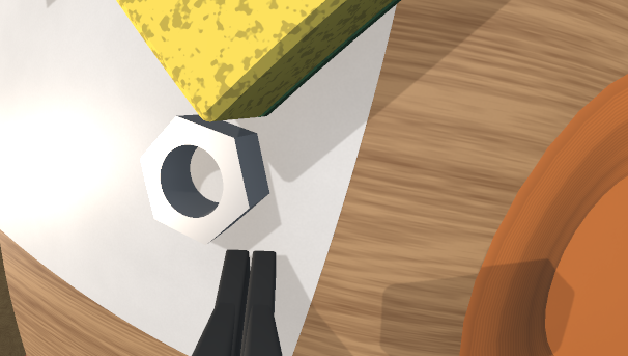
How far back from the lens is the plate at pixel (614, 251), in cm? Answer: The camera is 8.5 centimeters from the plate at pixel (614, 251).
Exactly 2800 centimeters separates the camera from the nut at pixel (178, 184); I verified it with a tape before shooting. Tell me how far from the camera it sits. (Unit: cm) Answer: About 10.5 centimeters, going by the photo. Is 2800 centimeters a typo?
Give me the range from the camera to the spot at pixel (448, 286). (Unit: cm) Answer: 10.2 centimeters from the camera.
